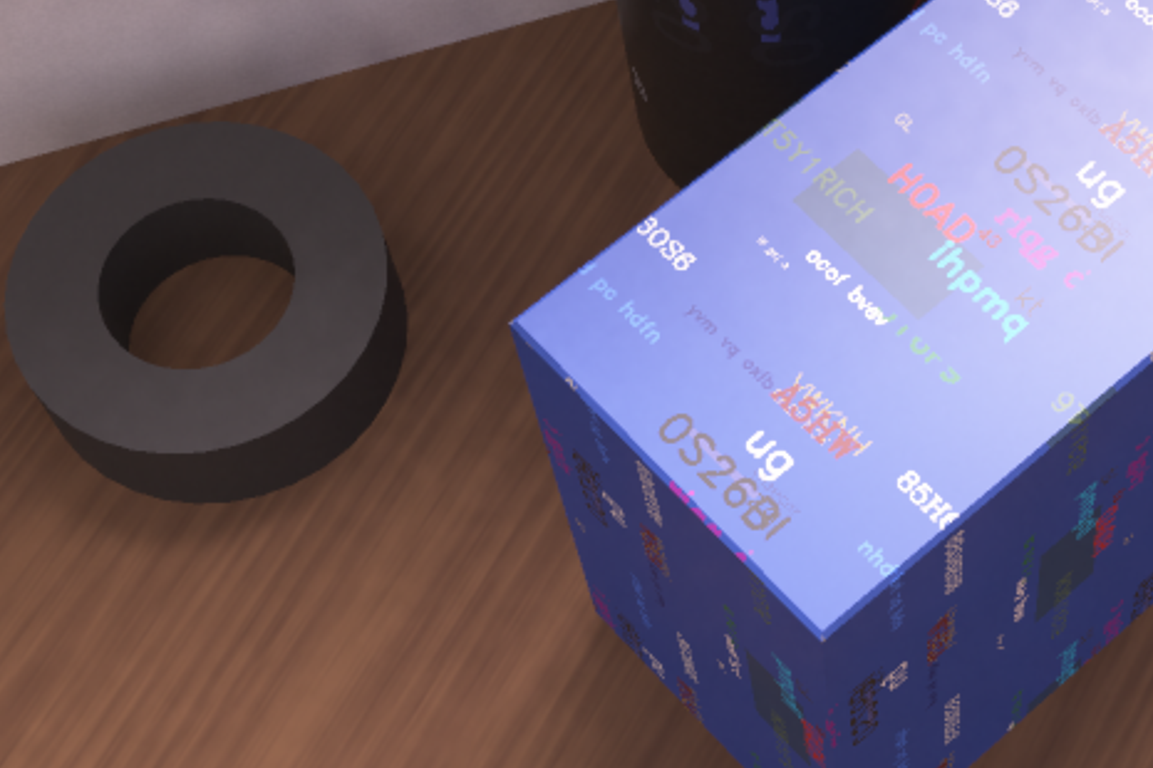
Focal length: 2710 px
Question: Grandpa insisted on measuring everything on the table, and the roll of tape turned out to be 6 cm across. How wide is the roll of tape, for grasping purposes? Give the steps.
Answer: Physical size ≈ 6.0 cm, as given
So the width is 6.0 cm.
